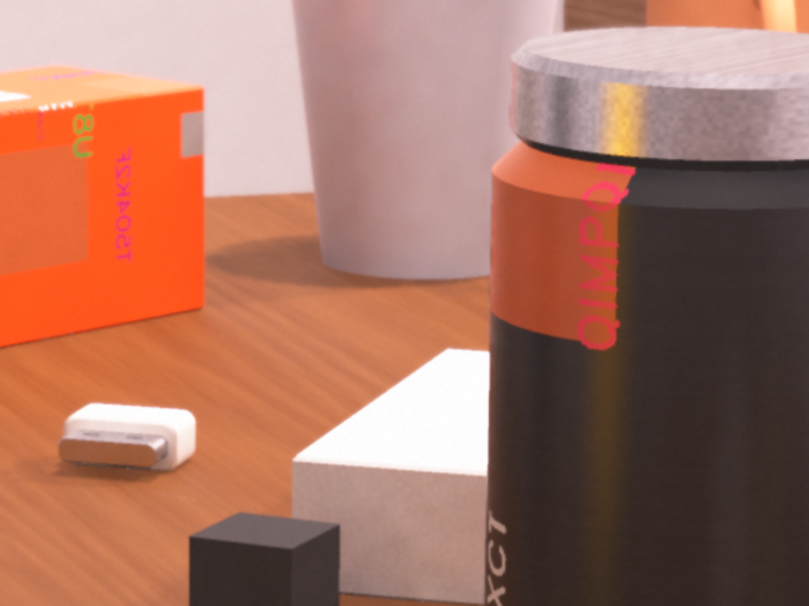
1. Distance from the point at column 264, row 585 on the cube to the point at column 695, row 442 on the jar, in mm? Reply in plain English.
Close to 158mm.
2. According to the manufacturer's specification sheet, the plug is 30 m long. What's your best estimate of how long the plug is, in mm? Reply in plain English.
It looks closer to 30mm, so I'd double-check that 30 m.
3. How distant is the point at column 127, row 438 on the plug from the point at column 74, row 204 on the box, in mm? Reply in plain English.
Approximately 161mm.
